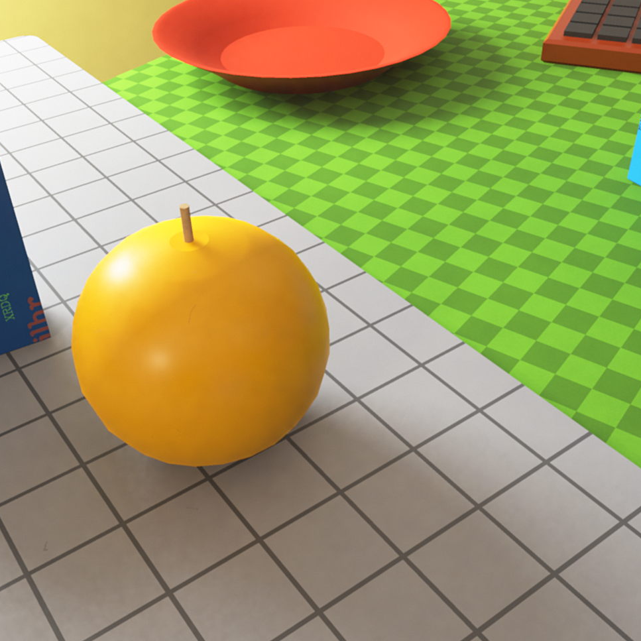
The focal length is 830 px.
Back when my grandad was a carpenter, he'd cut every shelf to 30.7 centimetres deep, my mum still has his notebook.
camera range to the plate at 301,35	52.6 centimetres
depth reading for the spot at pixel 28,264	27.1 centimetres
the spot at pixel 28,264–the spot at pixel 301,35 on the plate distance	31.3 centimetres
